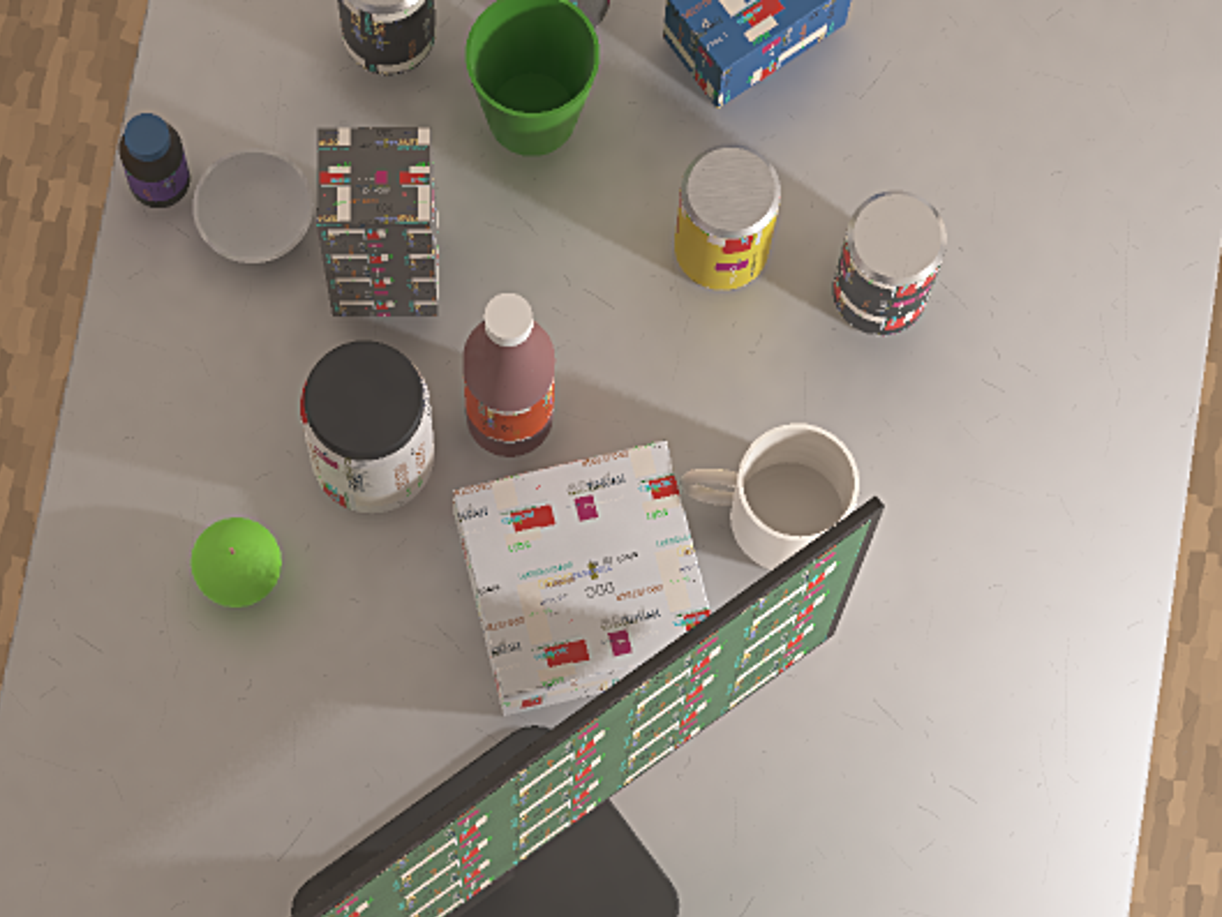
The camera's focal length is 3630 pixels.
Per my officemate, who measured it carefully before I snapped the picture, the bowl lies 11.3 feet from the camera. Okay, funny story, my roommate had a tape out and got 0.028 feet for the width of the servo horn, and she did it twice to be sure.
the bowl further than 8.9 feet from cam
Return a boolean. true
